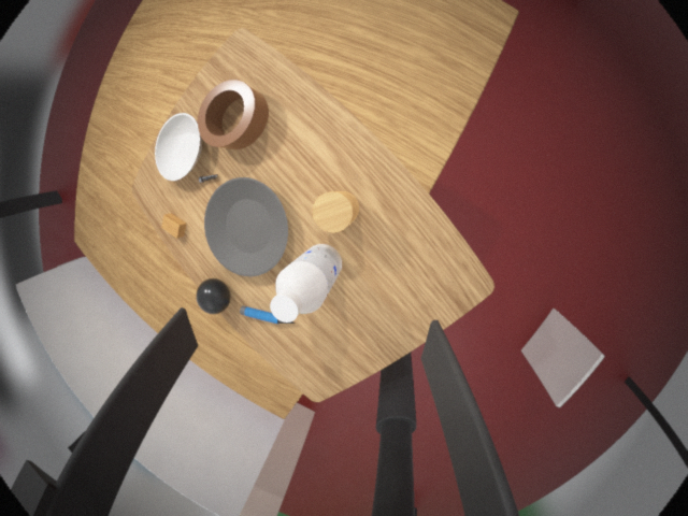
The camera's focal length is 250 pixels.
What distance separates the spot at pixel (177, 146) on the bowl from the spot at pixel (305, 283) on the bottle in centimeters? 39 centimetres
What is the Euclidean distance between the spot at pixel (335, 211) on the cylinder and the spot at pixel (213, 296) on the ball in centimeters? 26 centimetres
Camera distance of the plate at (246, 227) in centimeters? 40 centimetres
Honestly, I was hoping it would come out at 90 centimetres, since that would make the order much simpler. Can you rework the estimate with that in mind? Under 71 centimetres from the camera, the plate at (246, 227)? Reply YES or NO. YES
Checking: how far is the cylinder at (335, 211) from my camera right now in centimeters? 30 centimetres
